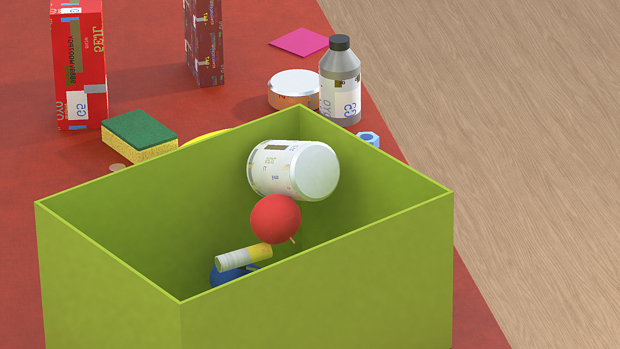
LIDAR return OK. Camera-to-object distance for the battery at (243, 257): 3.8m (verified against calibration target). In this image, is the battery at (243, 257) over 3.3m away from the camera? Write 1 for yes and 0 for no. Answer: 1
